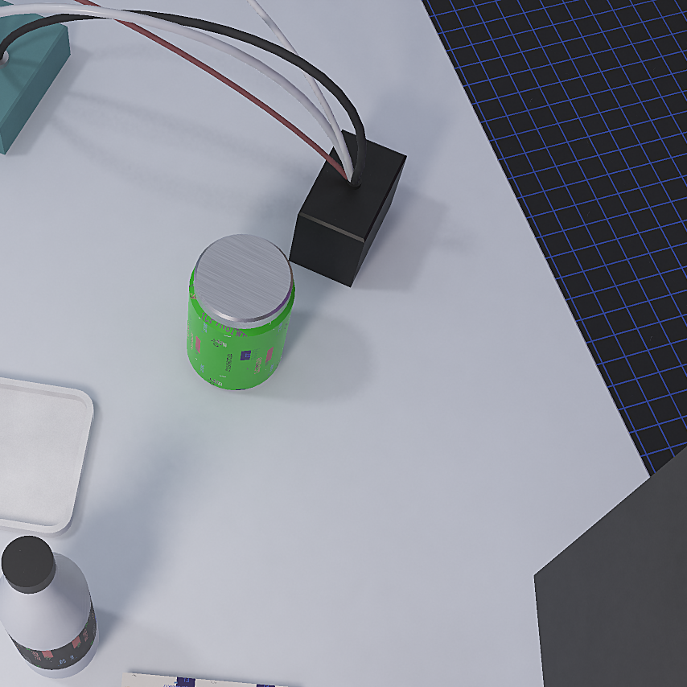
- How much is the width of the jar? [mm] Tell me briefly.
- Just about 75 mm.
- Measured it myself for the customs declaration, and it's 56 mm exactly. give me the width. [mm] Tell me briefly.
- The stated value is 56 mm.
